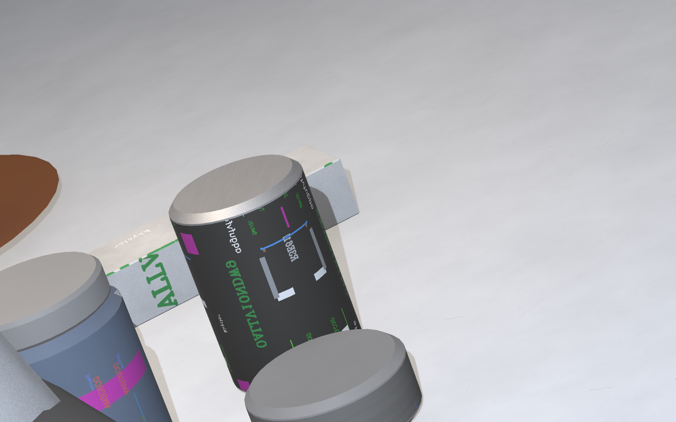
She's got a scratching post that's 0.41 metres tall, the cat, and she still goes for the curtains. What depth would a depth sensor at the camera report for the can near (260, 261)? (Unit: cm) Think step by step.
Physical size ≈ 7.3 cm
Edge pixels: (198, 292), (329, 242)
Size in the image = sqrt((329 - 198)^2 + (292 - 242)^2) = 140 px
Focal length ≈ 2750 px
Depth = focal length * physical size / size in the image = 2750 * 7.3 / 140 = 143.4 cm
